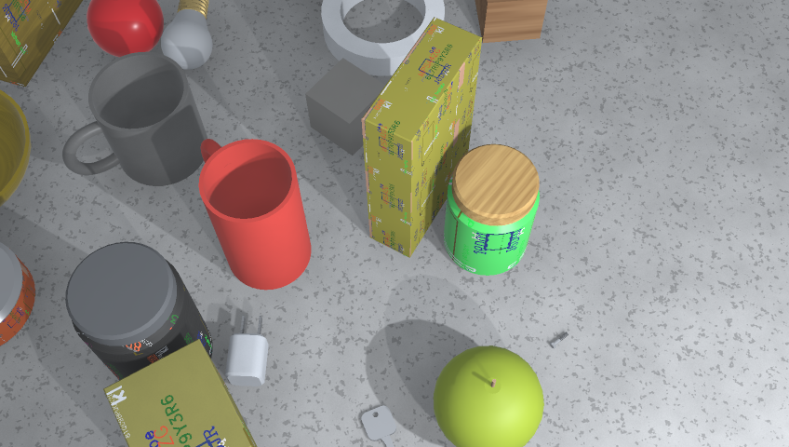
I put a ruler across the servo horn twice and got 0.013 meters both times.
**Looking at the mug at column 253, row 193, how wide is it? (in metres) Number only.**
0.064

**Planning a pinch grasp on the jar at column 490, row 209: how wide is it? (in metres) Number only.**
0.063

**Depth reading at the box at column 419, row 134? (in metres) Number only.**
0.546

